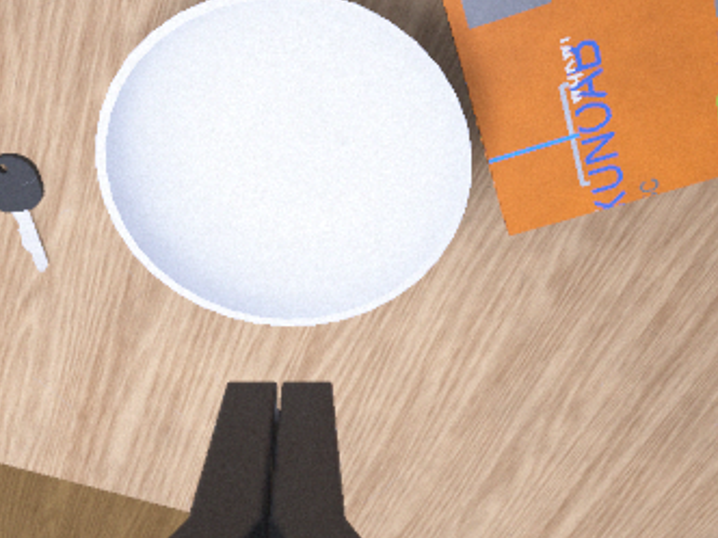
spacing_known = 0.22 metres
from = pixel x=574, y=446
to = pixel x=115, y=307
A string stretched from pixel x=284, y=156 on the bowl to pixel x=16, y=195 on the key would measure 0.105 metres.
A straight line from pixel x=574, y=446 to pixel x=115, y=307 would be 0.22 metres long.
